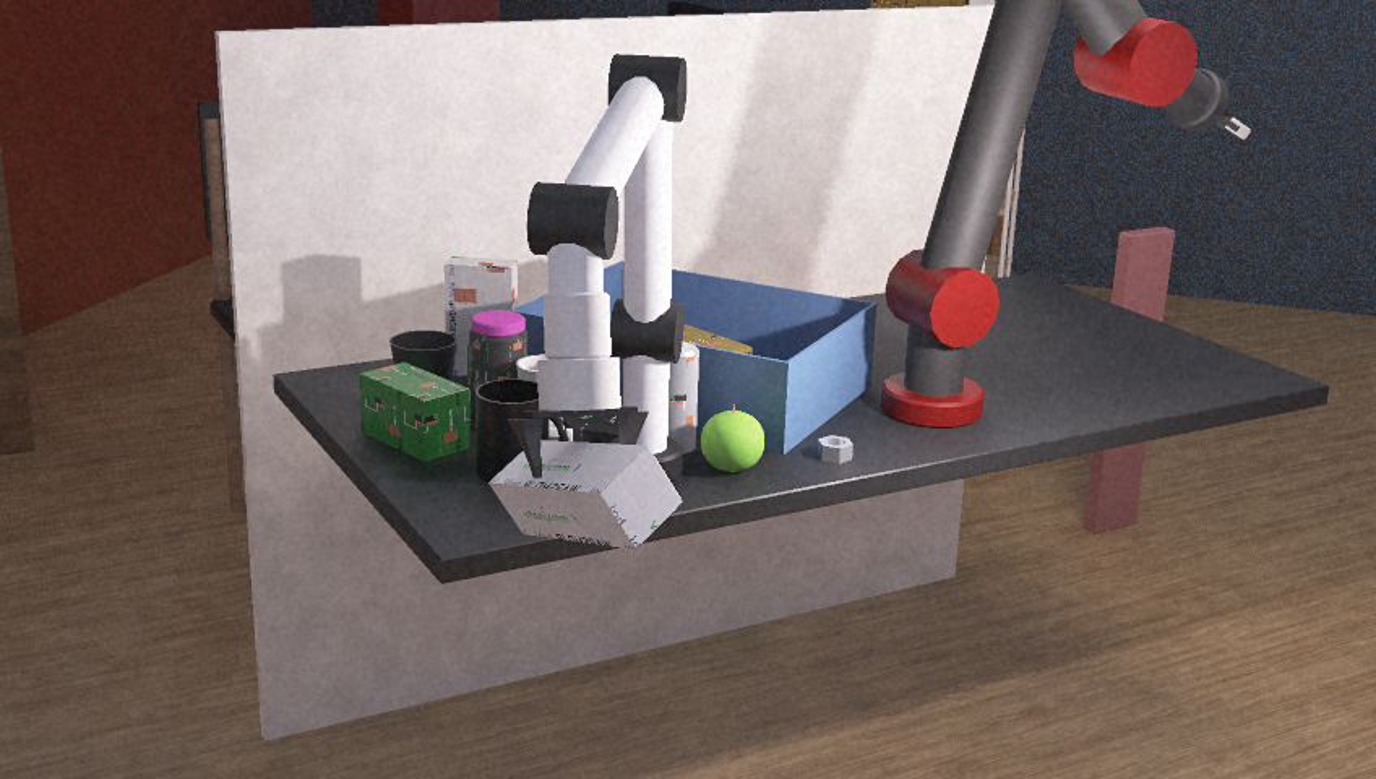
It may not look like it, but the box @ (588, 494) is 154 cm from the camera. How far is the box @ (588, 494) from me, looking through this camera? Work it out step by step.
Depth ≈ 154.0 cm (as stated)
Answer: 154.0 cm
